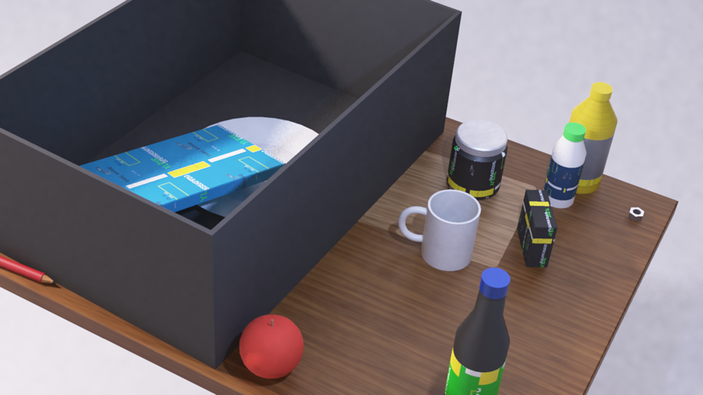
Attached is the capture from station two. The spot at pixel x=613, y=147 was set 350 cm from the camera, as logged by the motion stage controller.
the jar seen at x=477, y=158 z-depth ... 166.4 cm
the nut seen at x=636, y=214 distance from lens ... 172.1 cm
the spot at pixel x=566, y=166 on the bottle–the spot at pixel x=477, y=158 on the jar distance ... 14.1 cm
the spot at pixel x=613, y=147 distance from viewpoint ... 350 cm
